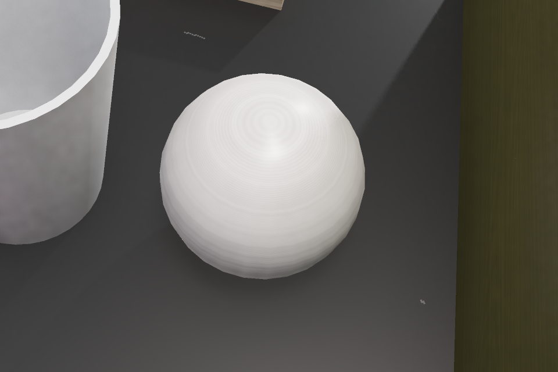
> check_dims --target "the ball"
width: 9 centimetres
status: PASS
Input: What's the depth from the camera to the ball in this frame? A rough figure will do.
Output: 41 centimetres.
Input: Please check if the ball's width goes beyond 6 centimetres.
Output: Yes.
